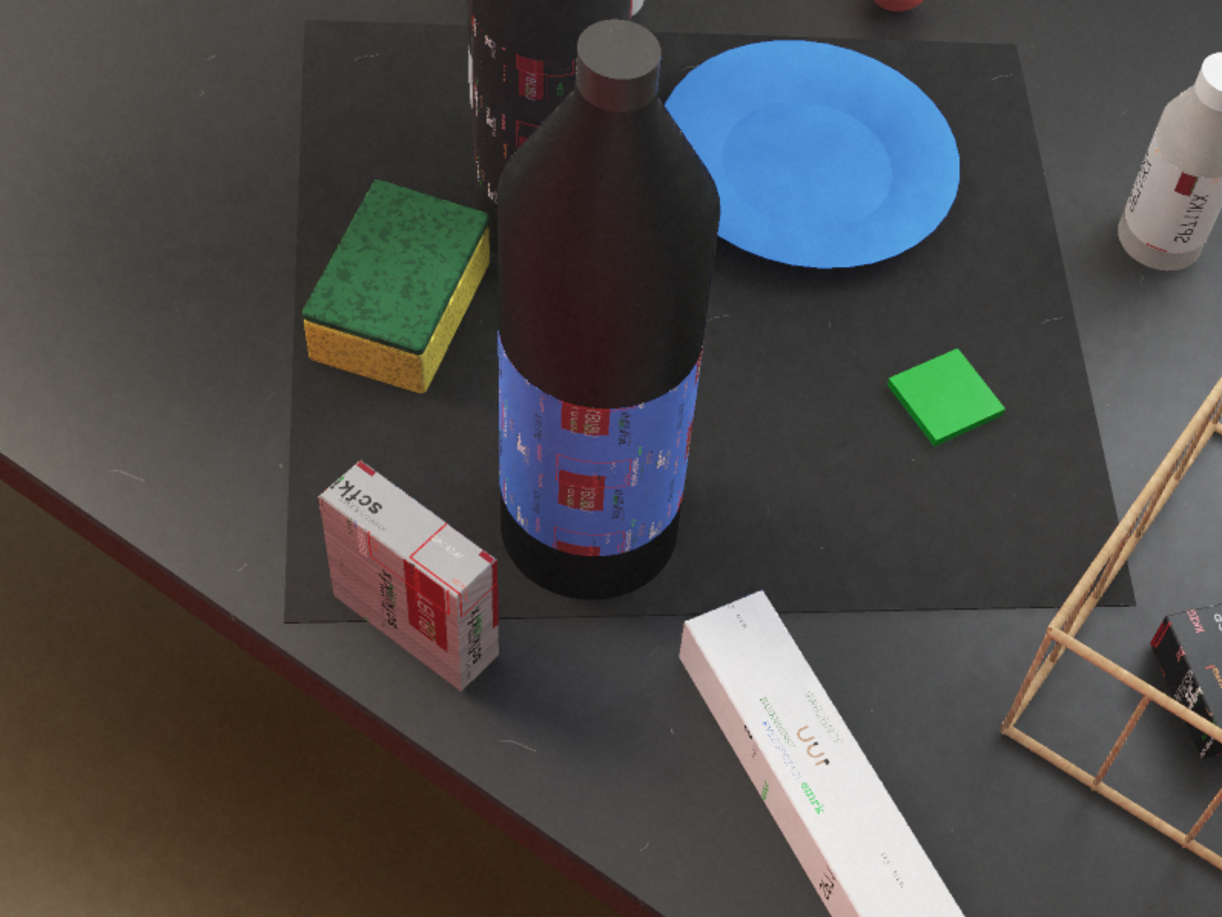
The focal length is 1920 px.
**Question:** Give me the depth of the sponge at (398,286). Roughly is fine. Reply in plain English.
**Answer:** Its depth is about 97cm.

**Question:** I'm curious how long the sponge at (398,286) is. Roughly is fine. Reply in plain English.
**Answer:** I make the sponge at (398,286) about 10cm.

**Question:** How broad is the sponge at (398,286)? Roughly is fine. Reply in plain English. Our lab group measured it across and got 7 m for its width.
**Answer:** About 7cm, going by the photo. Is 7 m a typo?

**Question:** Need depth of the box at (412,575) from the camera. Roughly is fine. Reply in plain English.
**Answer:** The depth is 84cm.

